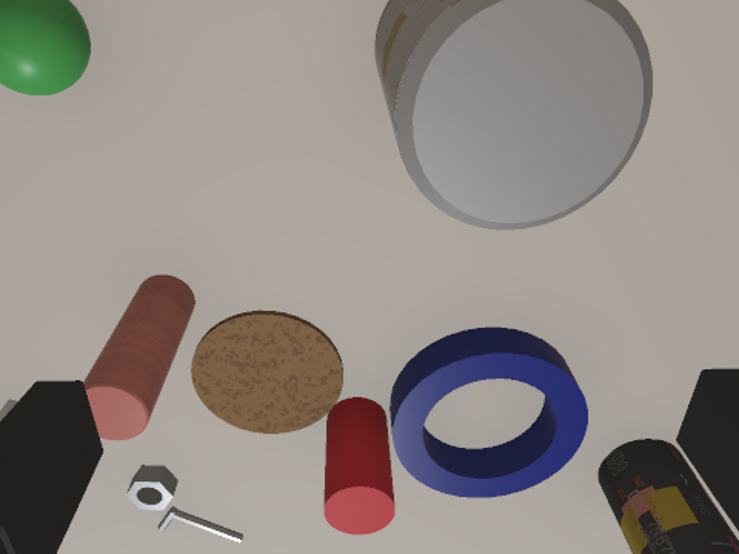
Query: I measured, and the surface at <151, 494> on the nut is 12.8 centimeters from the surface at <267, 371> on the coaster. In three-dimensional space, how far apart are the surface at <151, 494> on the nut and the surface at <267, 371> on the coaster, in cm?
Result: 12.8 centimeters.
